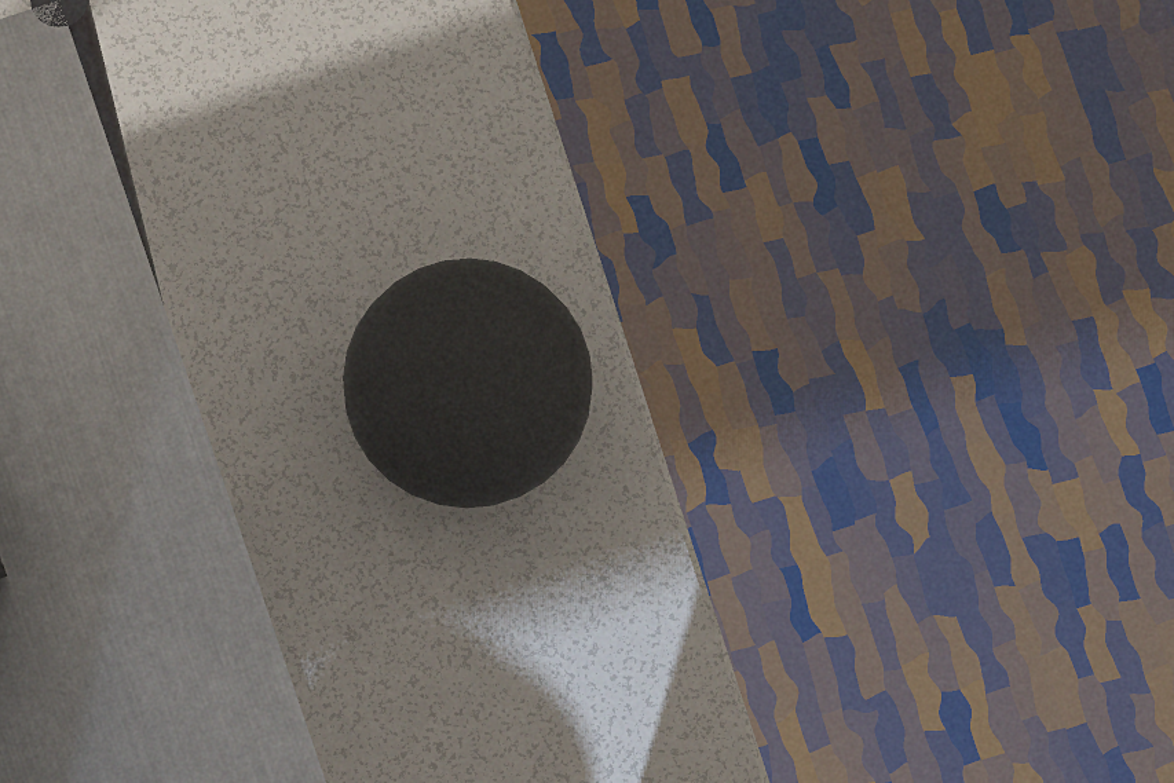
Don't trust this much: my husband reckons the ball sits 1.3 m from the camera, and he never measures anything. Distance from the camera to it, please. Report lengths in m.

Around 1.184 m.

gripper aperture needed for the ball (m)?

Around 0.066 m.

